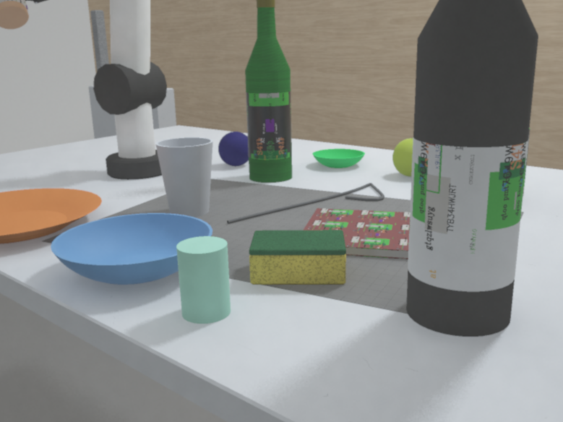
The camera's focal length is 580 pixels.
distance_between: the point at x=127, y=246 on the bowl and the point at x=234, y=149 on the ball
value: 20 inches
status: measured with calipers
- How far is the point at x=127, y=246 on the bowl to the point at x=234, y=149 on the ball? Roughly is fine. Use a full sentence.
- The straight-line distance between the point at x=127, y=246 on the bowl and the point at x=234, y=149 on the ball is 20 inches.
